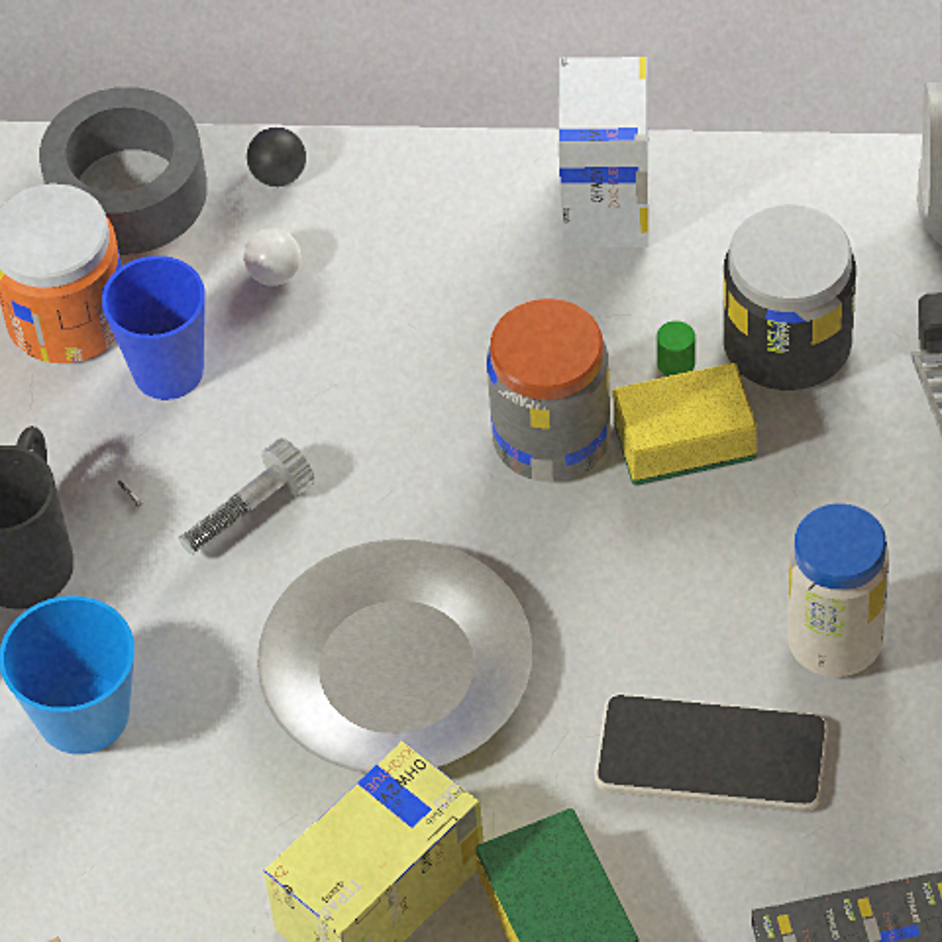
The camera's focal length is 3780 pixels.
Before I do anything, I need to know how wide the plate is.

About 0.18 m.

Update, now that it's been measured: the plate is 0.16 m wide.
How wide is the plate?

0.16 m.

